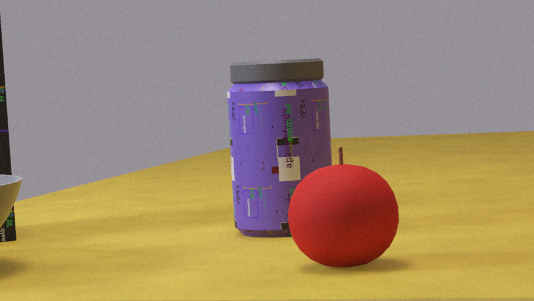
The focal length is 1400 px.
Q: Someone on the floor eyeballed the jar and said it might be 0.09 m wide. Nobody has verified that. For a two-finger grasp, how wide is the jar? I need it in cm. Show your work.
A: Depth: about 97.2 cm
Endpoints: (230, 151), (330, 146)
Size in the image = sqrt((330 - 230)^2 + (151 - 146)^2) = 100 px
True size = depth * size in the image / focal length = 97.2 * 100 / 1400 = 6.9 cm
